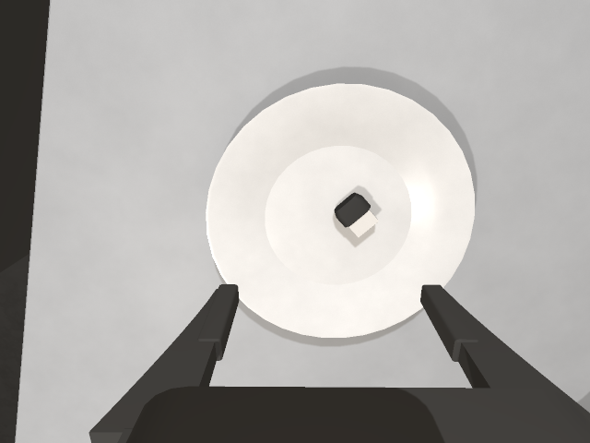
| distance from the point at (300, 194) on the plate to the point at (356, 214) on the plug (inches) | 2.1 |
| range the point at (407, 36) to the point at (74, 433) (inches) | 21.2 |
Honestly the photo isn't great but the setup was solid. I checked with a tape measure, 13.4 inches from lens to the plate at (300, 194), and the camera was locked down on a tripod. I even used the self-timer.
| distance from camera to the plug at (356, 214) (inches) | 13.1 |
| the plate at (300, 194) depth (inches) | 13.4 |
